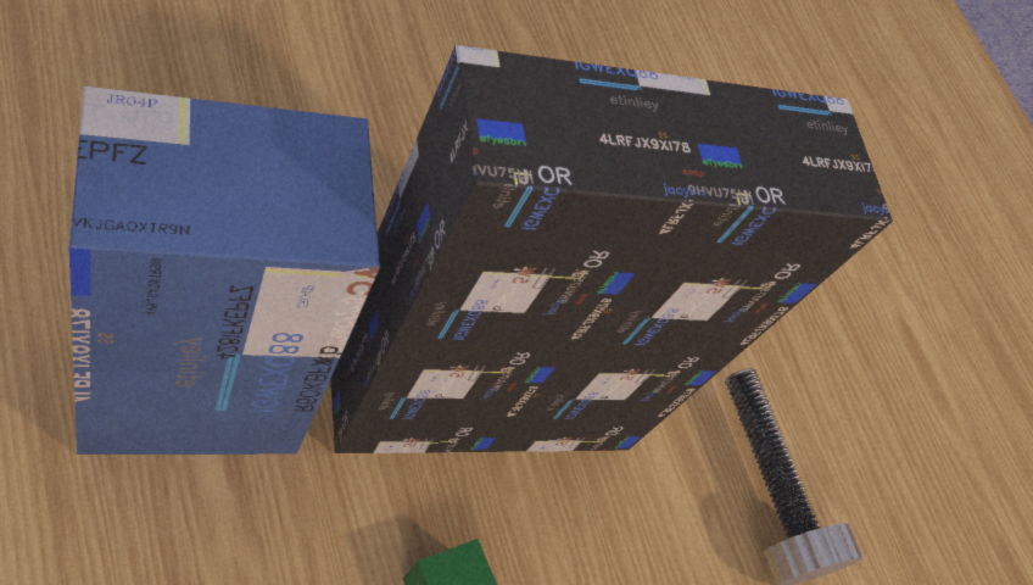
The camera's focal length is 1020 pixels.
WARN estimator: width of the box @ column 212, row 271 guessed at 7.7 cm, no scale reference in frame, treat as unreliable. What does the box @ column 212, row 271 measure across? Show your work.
Distance ~ 34.5 cm
Endpoints: (70, 270), (377, 270)
Apparent size = 377 - 70 = 307 px
Actual size = distance * apparent size / focal length = 34.5 * 307 / 1020 = 10.4 cm
